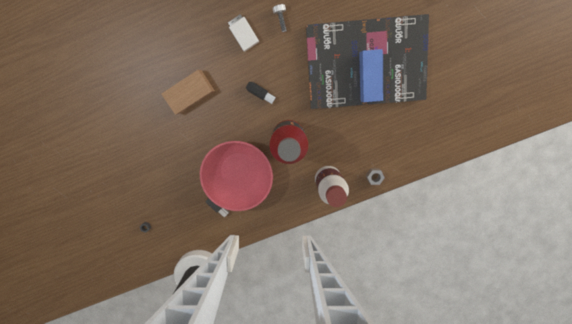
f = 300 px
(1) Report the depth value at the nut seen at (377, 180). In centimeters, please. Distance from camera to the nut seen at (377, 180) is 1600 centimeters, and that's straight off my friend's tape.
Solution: That 1600 centimeters doesn't fit this picture. I'd estimate 52 centimeters.
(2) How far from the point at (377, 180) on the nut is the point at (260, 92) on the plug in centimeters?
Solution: 25.1 centimeters.
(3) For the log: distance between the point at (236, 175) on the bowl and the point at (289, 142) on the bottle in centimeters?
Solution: 16.7 centimeters.
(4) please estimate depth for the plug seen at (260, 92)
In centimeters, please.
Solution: 47.9 centimeters.
